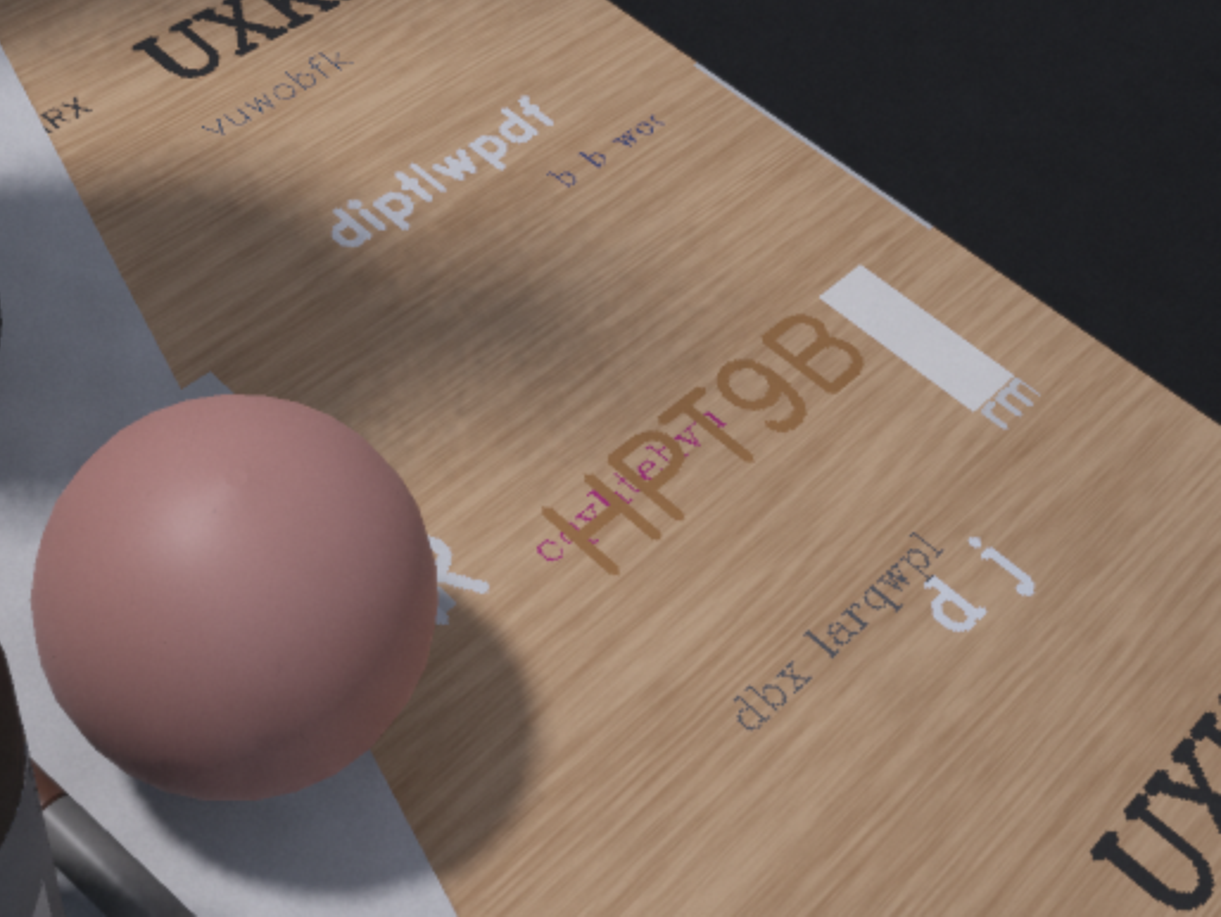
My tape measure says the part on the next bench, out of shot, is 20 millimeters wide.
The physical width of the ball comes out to 63 millimeters.
